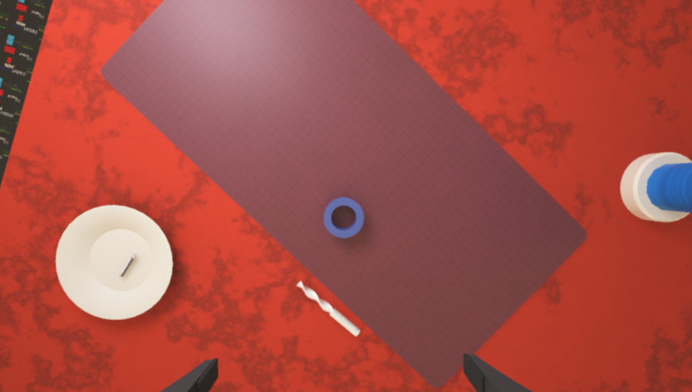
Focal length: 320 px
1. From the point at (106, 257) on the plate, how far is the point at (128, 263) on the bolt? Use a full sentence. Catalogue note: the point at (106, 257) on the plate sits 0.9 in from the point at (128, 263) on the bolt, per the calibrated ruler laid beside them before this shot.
From the point at (106, 257) on the plate to the point at (128, 263) on the bolt it is 0.9 in.
